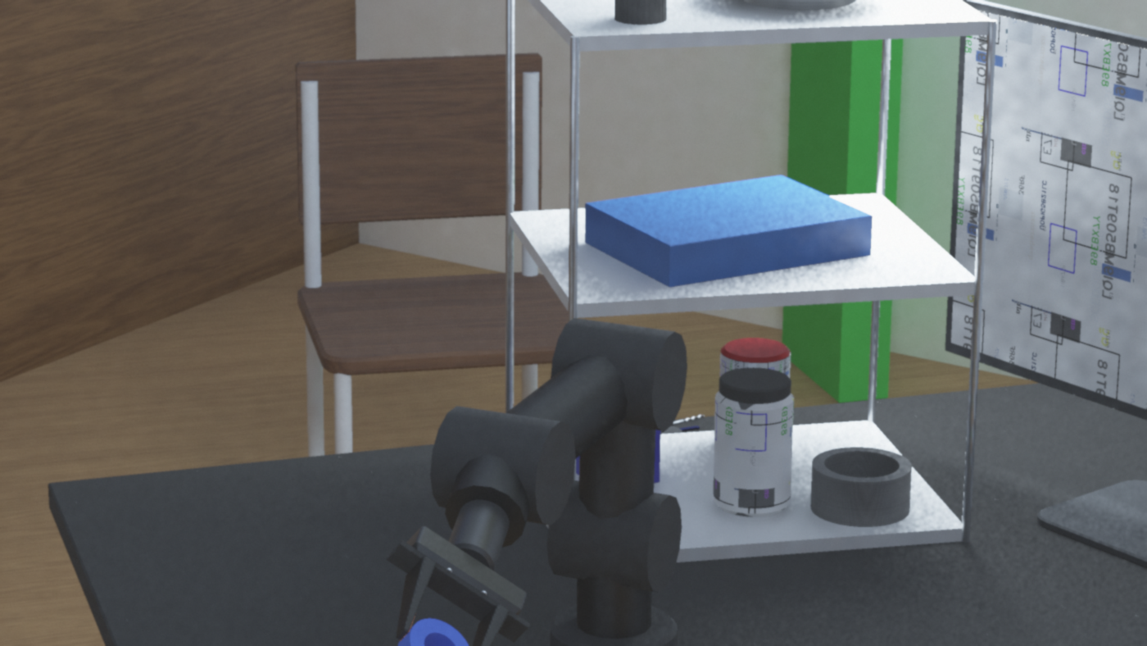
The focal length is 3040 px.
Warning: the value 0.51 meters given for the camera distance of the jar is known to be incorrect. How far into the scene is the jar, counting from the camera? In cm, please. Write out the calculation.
Physical size ≈ 7.7 cm
Edges: (715, 441), (791, 443)
Apparent size = √((791 − 715)² + (443 − 441)²) = 76 px
Distance from the camera = focal length × physical size / apparent size = 3040 × 7.7 / 76 = 308.0 cm
